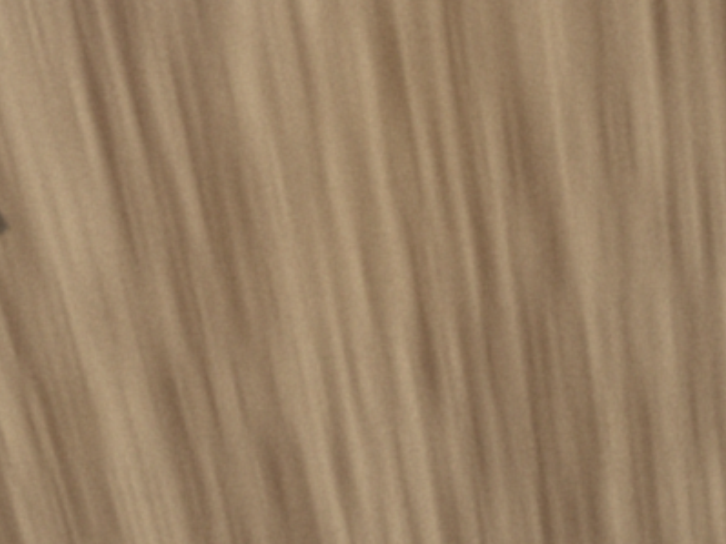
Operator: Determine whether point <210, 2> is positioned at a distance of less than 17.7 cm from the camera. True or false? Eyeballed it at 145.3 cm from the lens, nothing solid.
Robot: True
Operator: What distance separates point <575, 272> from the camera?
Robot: 12.1 cm
